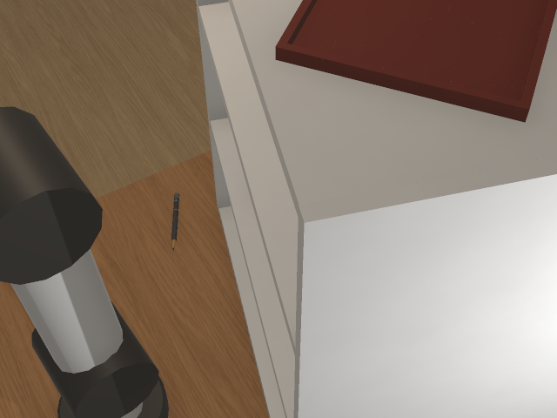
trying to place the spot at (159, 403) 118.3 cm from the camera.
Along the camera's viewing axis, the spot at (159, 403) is 102.4 cm out.
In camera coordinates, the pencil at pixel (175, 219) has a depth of 124.3 cm.
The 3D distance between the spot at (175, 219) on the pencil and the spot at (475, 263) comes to 71.2 cm.
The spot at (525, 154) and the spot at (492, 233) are 6.2 cm apart.
